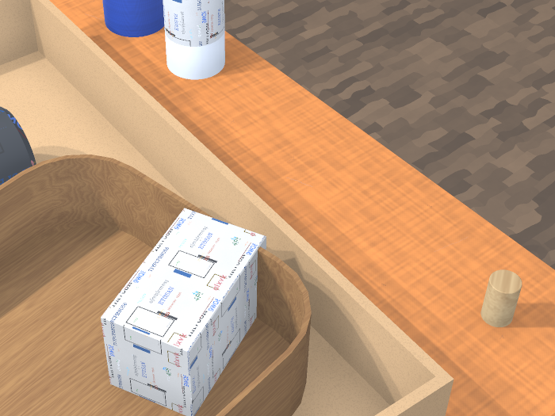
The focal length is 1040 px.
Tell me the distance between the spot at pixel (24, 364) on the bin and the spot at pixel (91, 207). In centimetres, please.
15.5cm

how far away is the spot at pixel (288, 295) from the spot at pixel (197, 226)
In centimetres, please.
8.6cm

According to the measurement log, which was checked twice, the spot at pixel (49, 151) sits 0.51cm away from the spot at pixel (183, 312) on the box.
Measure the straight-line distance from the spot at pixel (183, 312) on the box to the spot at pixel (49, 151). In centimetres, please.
That 0.51cm doesn't fit this picture. I'd estimate 31cm.

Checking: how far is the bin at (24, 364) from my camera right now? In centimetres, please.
77.7cm

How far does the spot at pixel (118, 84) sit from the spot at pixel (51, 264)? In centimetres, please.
18.3cm

